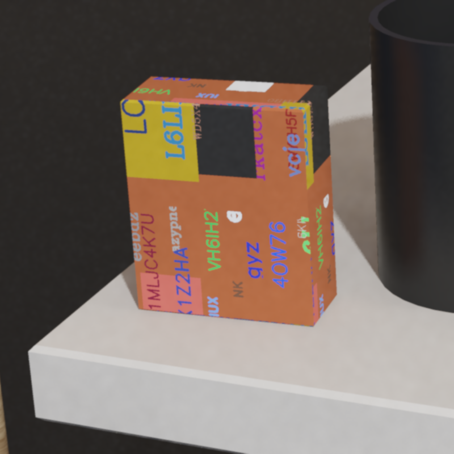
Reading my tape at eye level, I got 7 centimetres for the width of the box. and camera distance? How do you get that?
Physical span ≈ 7.0 cm (as stated)
Opposite edges: (130, 206), (332, 197)
Apparent span = √((332 − 130)² + (206 − 197)²) = 202 px
Focal length ≈ 1910 px
Depth = focal length × physical span ÷ apparent span = 1910 × 7.0 ÷ 202 = 66.2 cm
